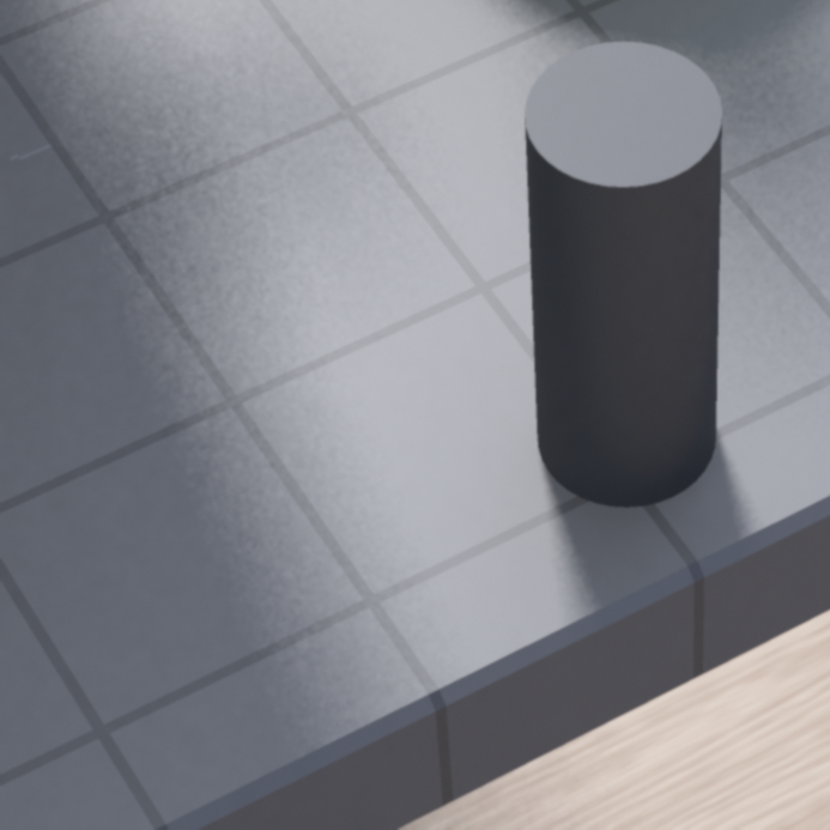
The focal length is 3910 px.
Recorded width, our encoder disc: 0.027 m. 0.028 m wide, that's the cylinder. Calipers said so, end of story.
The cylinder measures 0.028 m across.
